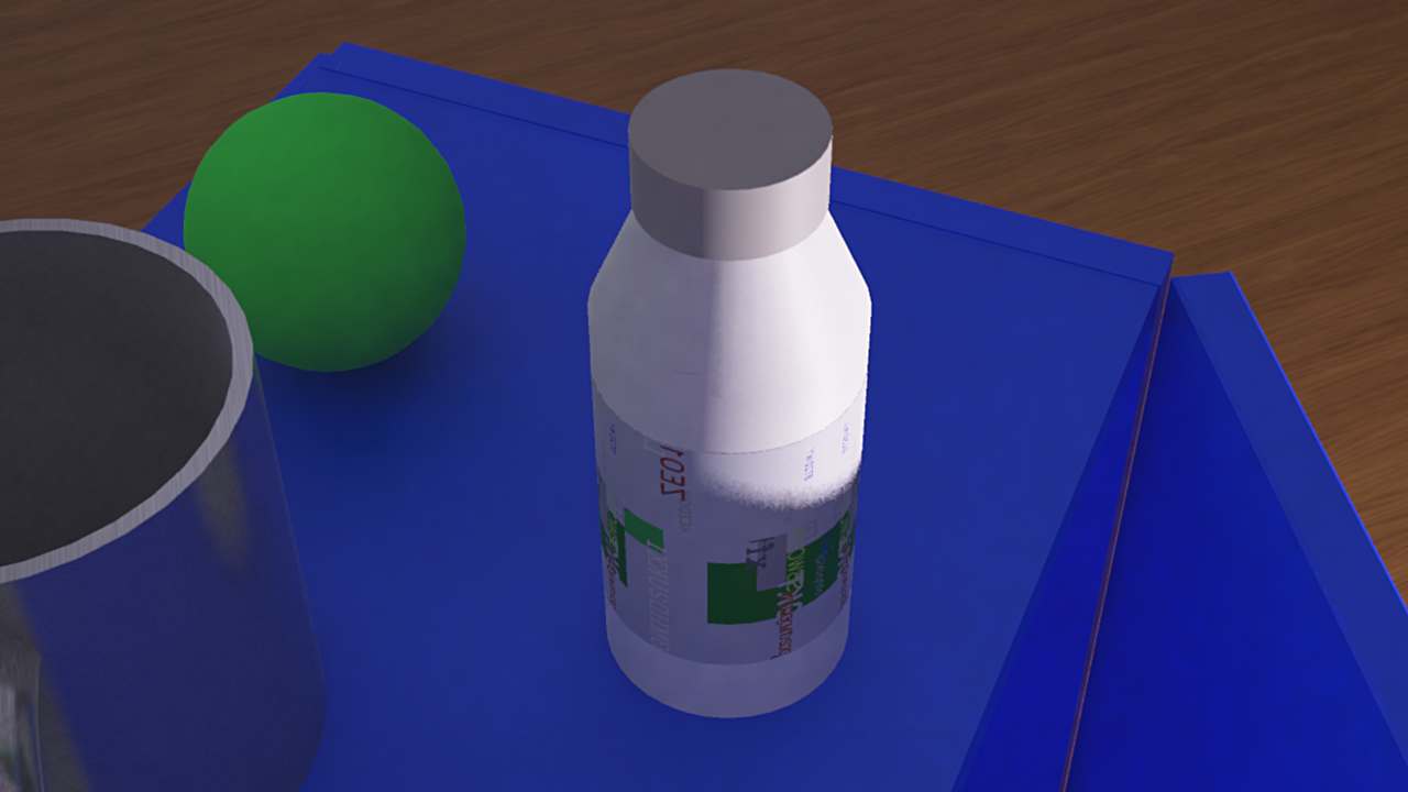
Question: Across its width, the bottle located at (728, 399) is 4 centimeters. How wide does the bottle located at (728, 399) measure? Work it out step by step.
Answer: True size ≈ 4.0 cm (your figure)
So the width is 4.0 cm.
